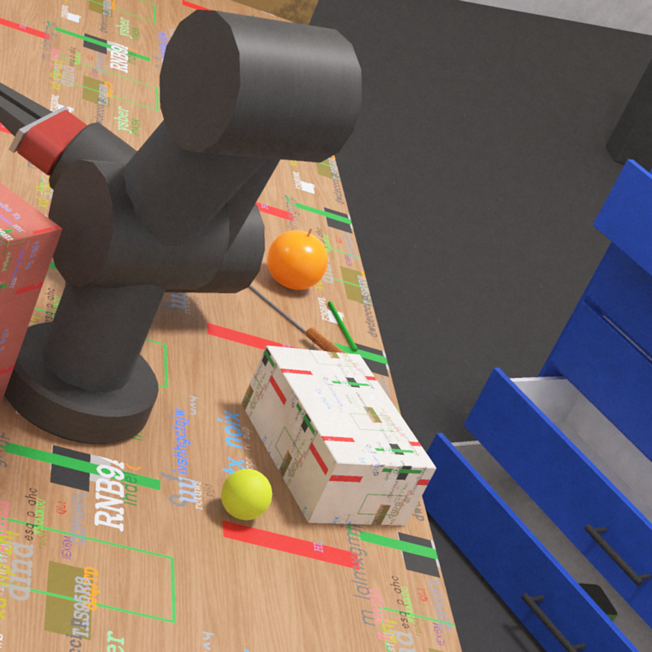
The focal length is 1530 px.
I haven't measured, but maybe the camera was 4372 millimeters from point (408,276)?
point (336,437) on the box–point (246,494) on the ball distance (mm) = 97
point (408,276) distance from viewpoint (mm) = 3209
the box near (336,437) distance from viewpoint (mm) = 1235
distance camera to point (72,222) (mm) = 1153
